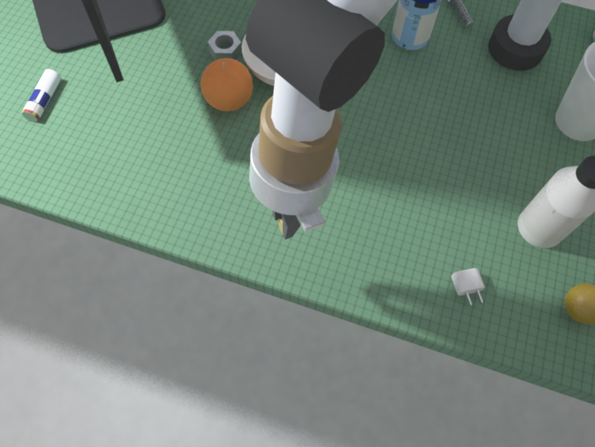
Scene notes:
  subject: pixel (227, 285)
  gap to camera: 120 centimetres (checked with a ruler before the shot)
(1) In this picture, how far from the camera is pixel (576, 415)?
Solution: 109.5 centimetres.
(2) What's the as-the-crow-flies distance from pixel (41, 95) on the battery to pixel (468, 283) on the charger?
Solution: Straight line: 46.1 centimetres.
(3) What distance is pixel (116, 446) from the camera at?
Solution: It's 105.7 centimetres away.
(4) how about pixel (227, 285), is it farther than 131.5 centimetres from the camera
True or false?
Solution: False
